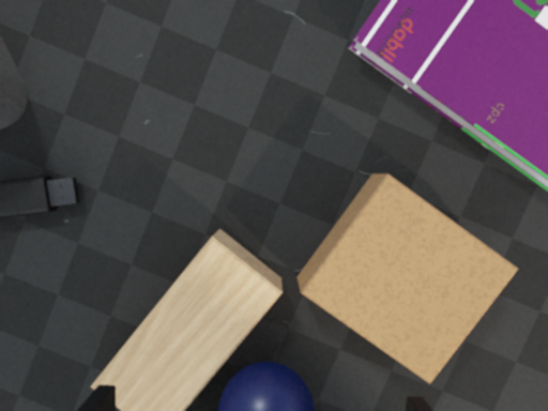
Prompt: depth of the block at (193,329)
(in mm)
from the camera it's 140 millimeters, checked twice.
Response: 140 millimeters

